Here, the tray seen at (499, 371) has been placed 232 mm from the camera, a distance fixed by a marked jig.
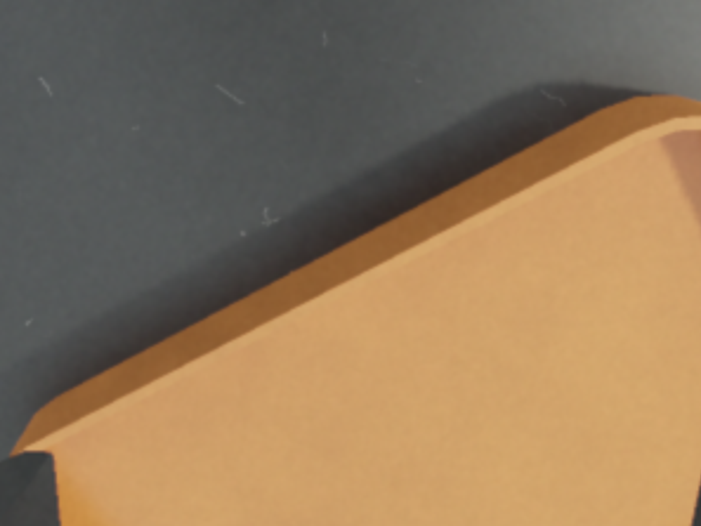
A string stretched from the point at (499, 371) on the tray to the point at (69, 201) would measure 127 mm.
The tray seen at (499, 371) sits 232 mm from the camera.
